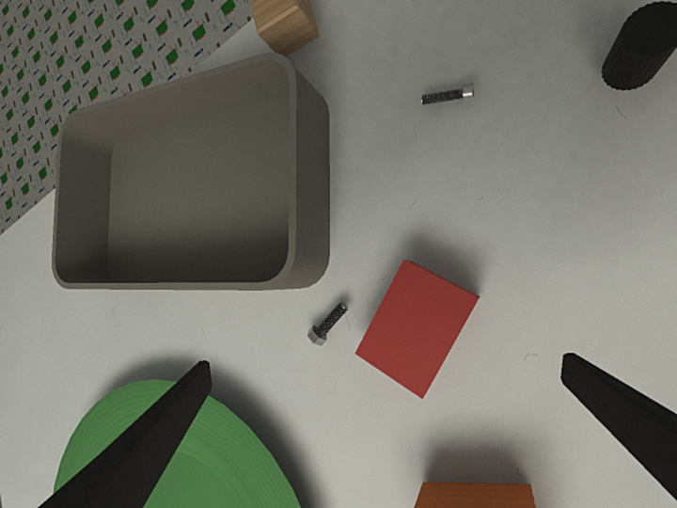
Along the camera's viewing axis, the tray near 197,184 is 0.228 m out.
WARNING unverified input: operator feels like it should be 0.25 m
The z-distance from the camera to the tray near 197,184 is 0.228 m.
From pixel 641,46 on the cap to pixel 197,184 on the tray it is 0.221 m.
